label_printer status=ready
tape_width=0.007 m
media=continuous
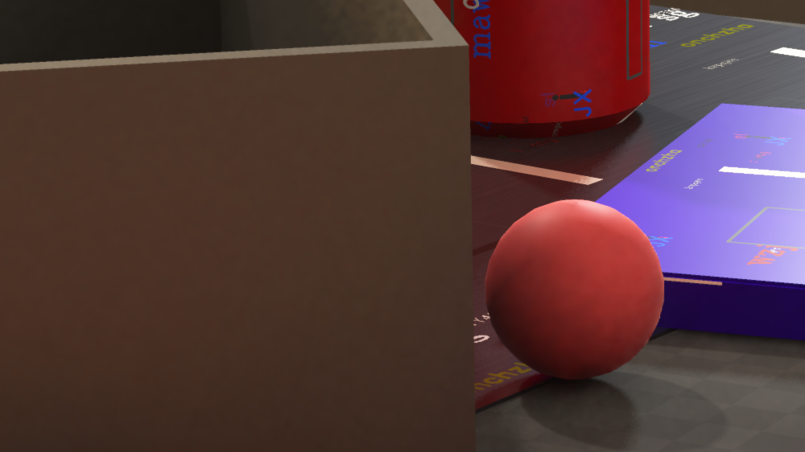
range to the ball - 0.997 m
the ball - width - 0.042 m
